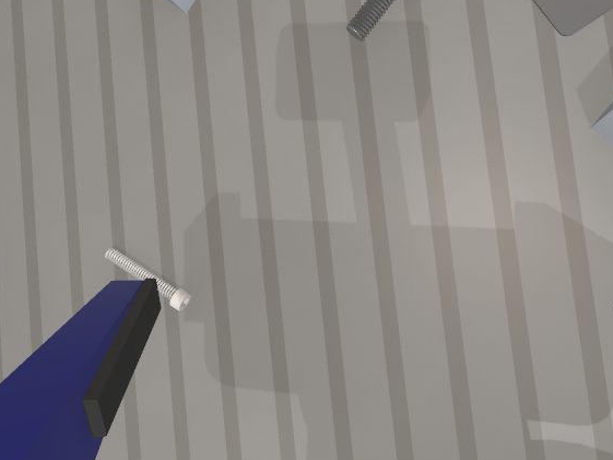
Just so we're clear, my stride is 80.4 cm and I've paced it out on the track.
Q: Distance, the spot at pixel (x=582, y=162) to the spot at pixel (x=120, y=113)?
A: 17.1 cm.
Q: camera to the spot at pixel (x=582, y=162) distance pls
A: 17 cm.
